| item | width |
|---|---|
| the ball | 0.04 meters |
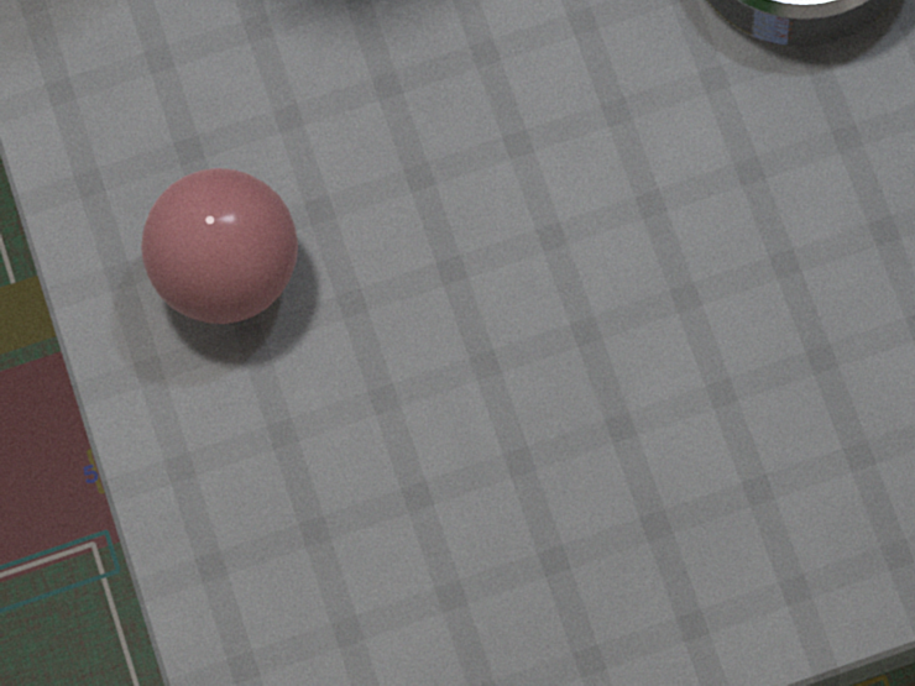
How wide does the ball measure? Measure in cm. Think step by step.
Actual size ≈ 4.0 cm (given)
No estimate is needed, so the answer is 4.0 cm.
